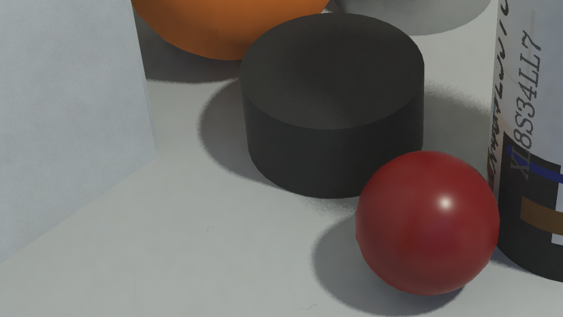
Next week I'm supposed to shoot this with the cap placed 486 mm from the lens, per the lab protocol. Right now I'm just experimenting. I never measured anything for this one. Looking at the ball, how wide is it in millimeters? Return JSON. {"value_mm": 38}
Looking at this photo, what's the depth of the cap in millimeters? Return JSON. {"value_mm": 366}
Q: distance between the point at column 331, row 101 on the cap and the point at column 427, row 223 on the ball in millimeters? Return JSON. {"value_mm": 62}
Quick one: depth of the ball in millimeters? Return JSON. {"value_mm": 324}
